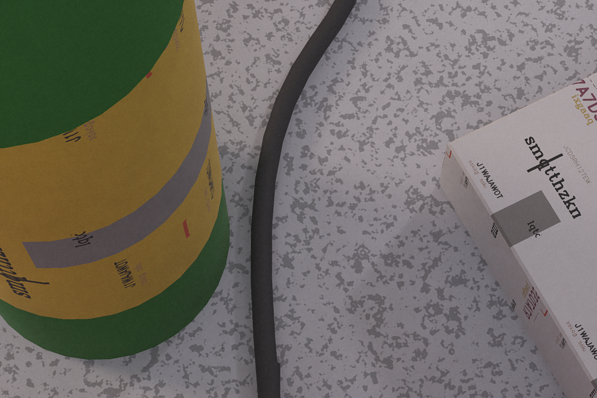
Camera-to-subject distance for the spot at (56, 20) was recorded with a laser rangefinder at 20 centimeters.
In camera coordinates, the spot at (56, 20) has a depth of 20 centimeters.
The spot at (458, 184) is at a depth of 34.6 centimeters.
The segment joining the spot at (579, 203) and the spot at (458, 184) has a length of 3 centimeters.
